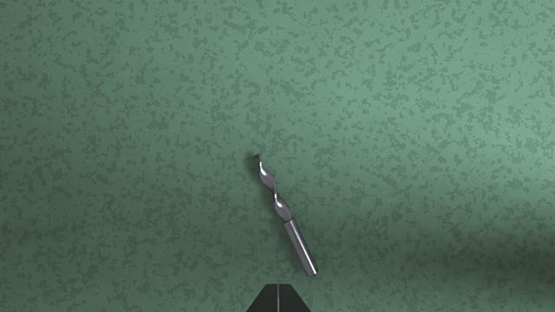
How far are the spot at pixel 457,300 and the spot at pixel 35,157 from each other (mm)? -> 409 mm.
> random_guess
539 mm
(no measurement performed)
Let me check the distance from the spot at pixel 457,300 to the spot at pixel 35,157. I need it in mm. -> 409 mm.
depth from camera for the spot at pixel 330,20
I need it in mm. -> 285 mm.
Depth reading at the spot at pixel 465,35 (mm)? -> 281 mm.
